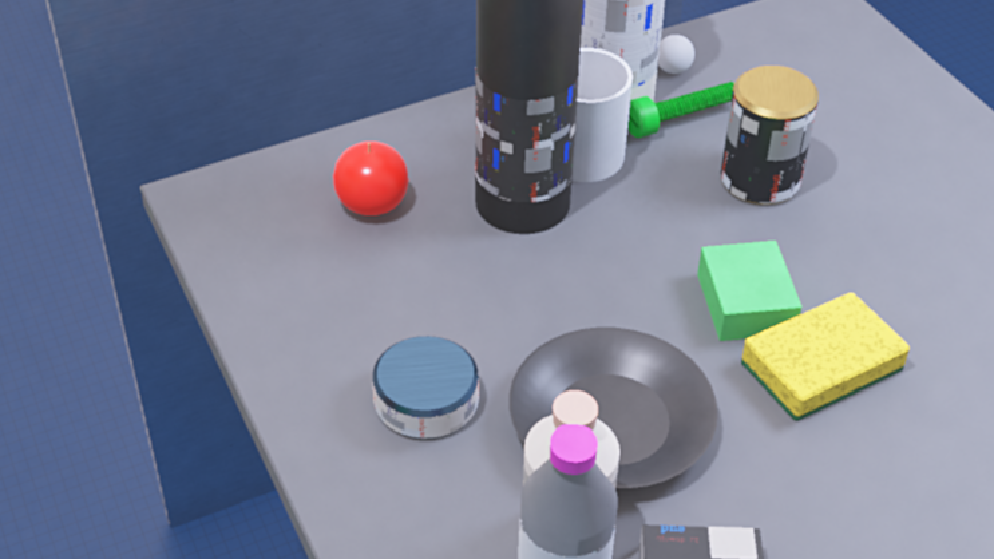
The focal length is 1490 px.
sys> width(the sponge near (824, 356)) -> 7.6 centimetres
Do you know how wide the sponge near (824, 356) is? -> 7.6 centimetres
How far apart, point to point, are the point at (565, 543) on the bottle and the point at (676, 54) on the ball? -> Roughly 64.9 centimetres
